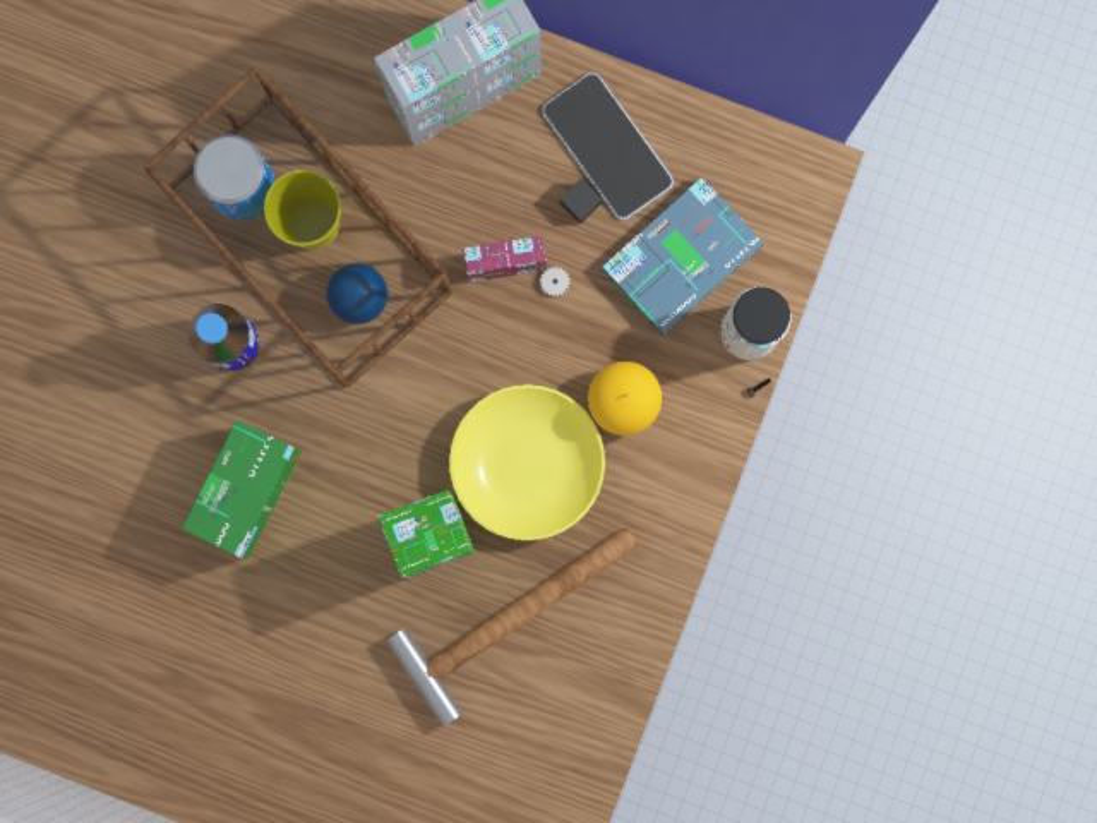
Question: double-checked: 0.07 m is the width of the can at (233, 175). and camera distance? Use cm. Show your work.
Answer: Physical size ~ 7.0 cm, as given
Edges: (210, 198), (260, 154)
Size in the image = sqrt((260 - 210)**2 + (198 - 154)**2) = 67 px
Focal length ~ 2190 px
Distance from the camera = focal length * physical size / size in the image = 2190 * 7.0 / 67 = 228.8 cm
